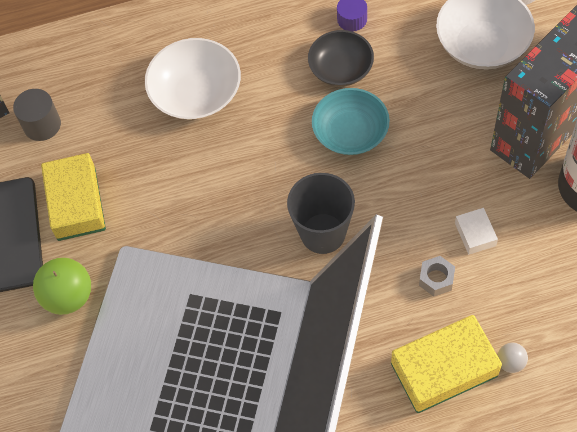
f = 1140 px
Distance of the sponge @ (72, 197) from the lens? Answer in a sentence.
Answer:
The camera is 1.38 m from the sponge @ (72, 197).
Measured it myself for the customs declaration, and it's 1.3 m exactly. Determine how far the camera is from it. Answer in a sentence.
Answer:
You said it's 1.3 m.
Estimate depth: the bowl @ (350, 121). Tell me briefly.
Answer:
1.36 m.
